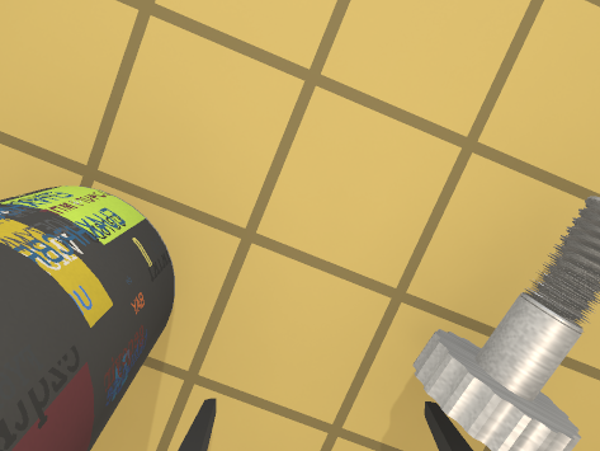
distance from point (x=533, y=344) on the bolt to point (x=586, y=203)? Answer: Roughly 3.6 cm.
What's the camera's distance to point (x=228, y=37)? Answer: The depth is 11.8 cm.
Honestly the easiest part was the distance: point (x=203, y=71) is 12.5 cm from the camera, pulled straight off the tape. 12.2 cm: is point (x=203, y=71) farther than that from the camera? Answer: yes
